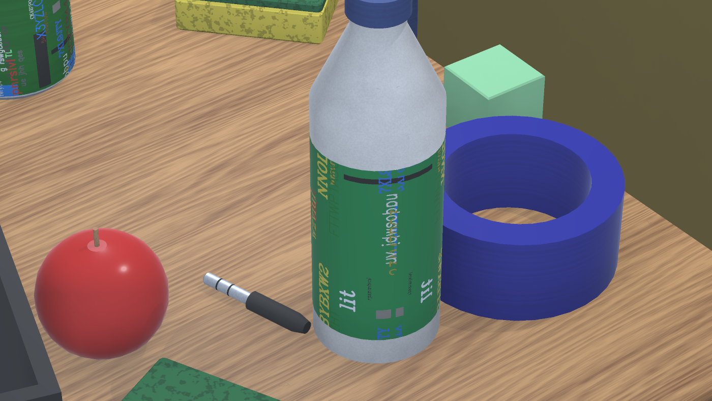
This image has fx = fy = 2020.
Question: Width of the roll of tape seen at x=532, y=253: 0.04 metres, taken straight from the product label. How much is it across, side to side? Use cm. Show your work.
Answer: True size ≈ 4.0 cm, as given
There's nothing to calculate: the width is 4.0 cm.
